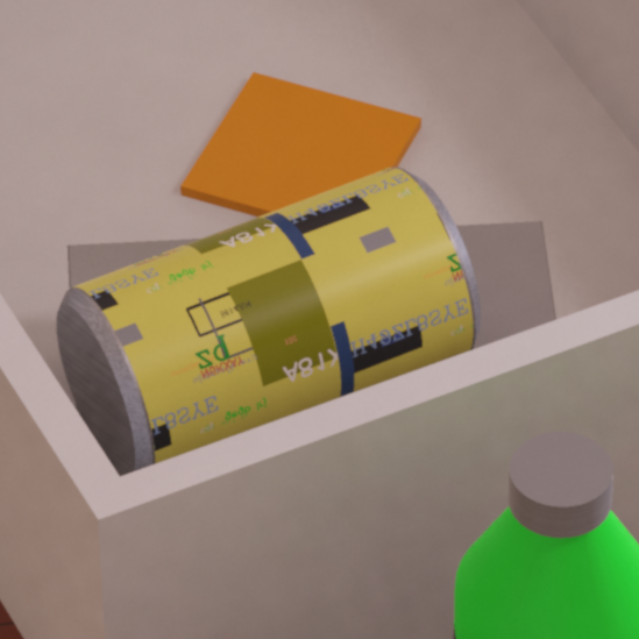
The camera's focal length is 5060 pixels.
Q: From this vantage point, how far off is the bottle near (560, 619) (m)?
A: 1.46 meters
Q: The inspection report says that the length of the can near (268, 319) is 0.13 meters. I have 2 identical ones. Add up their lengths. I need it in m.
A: 0.26 meters
